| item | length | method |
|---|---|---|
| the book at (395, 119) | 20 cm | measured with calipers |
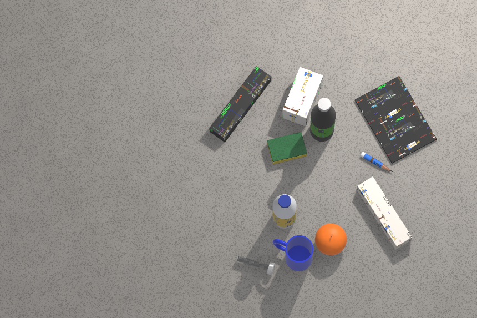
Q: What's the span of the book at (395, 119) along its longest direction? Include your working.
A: True size = 20.0 cm (from the question)
There's nothing to calculate: the length is 20.0 cm.
